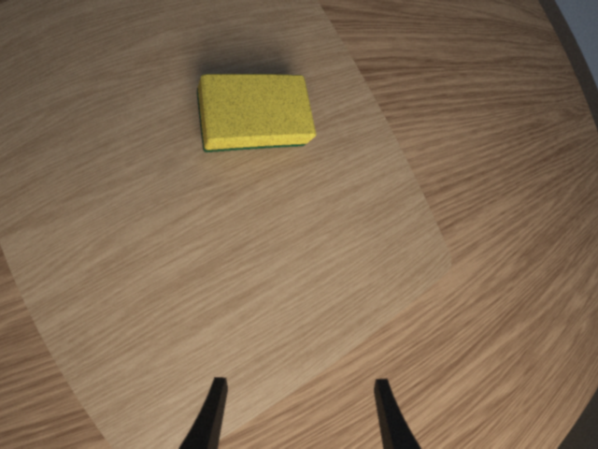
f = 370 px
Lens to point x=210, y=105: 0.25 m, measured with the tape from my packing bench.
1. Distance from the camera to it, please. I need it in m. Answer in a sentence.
The depth is 0.25 m.
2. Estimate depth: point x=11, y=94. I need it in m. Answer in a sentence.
The depth is 0.212 m.
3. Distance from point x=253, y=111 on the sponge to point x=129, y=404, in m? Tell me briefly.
Straight line: 0.23 m.
